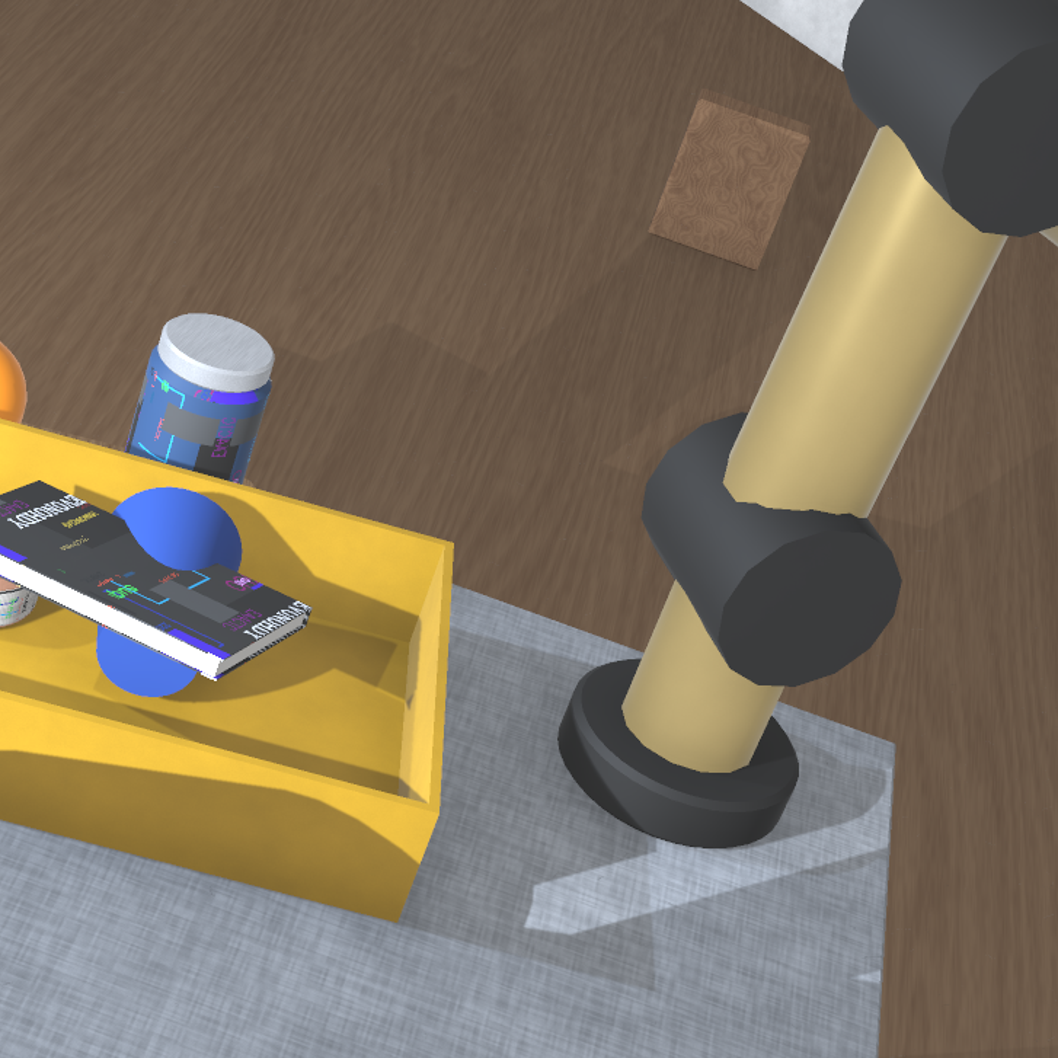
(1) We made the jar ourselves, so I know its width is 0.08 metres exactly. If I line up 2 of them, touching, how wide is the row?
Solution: 0.16 metres
